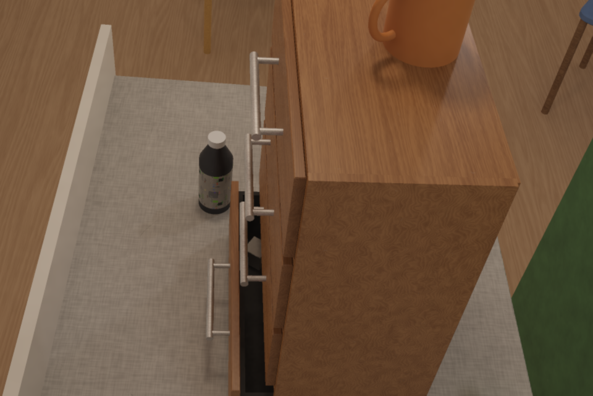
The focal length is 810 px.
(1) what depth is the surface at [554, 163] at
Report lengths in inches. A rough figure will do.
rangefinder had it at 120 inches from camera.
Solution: 120 inches
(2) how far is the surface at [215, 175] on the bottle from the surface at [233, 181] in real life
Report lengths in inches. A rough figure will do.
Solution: Roughly 3 inches
